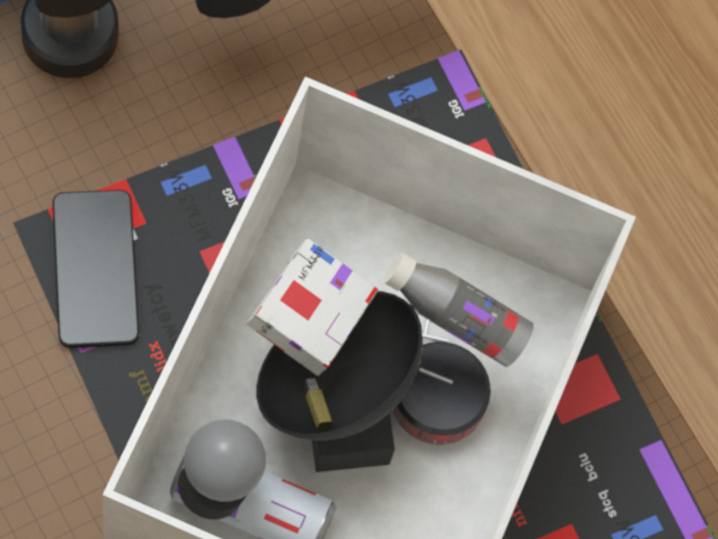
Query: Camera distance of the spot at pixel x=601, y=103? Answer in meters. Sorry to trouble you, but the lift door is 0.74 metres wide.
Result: 3.17
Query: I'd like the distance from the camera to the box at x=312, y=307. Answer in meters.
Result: 2.12
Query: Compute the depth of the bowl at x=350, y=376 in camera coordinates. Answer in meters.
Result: 2.17
